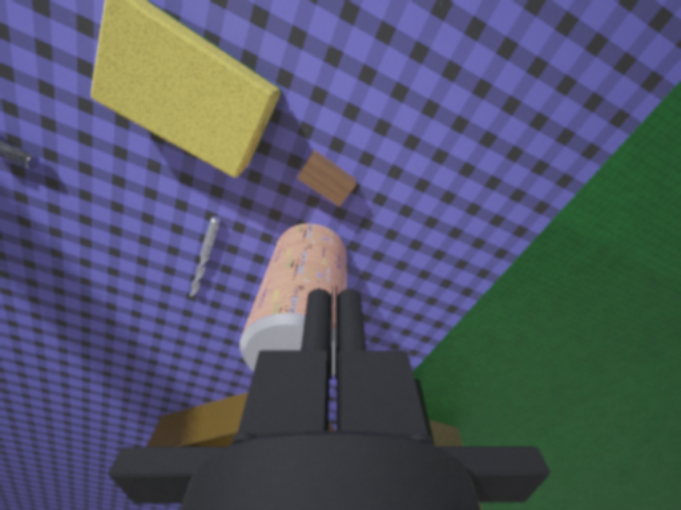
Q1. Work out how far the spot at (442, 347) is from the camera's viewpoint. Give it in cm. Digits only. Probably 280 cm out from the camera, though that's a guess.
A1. 162.4

